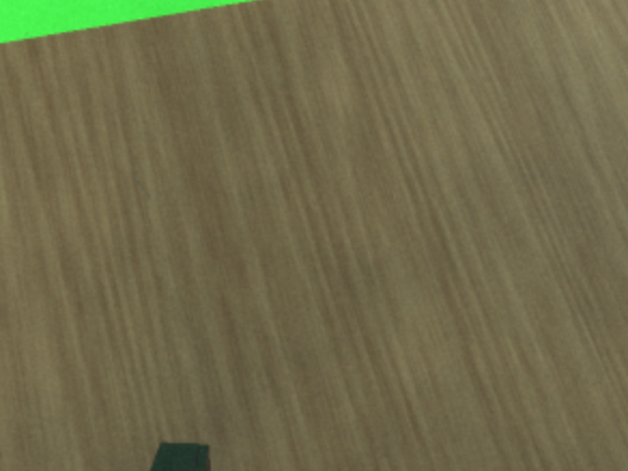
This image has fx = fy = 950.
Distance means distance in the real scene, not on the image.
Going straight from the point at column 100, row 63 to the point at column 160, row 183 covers 0.032 meters.
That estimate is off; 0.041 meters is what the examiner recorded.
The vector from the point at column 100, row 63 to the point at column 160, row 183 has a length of 0.041 meters.
